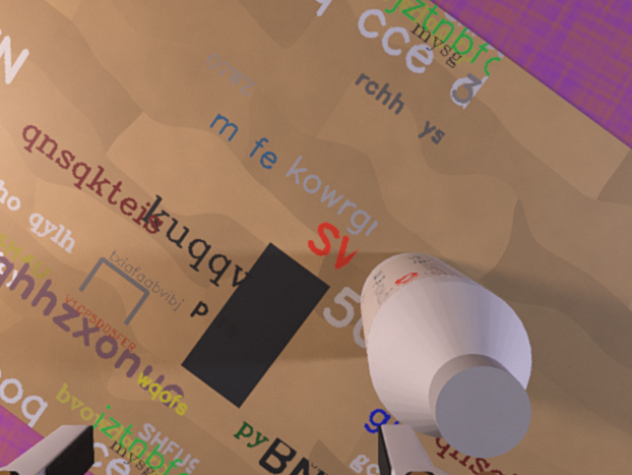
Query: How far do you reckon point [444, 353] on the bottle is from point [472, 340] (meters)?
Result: 0.012 meters.
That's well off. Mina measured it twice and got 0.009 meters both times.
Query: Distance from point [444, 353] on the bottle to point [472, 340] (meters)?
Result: 0.009 meters.
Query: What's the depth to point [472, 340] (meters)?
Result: 0.139 meters.
